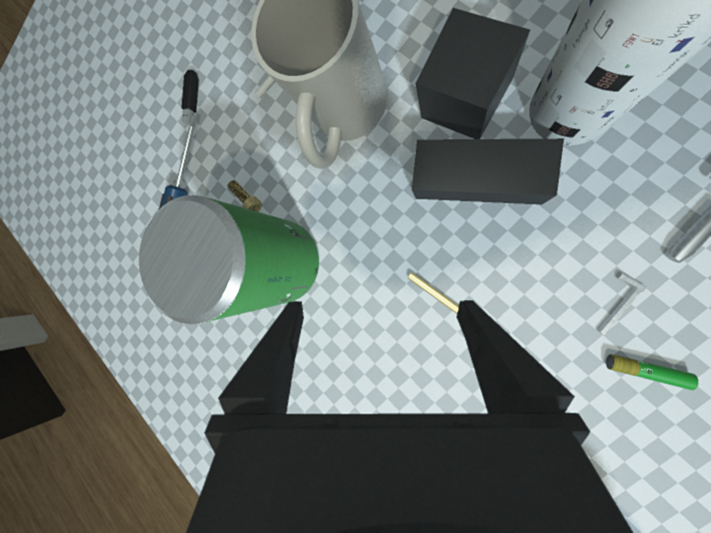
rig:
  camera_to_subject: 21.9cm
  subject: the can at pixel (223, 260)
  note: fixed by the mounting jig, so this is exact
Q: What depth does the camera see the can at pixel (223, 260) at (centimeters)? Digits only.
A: 21.9
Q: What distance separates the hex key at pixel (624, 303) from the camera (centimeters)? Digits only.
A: 26.9
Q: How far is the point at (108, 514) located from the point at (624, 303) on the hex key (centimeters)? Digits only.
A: 273
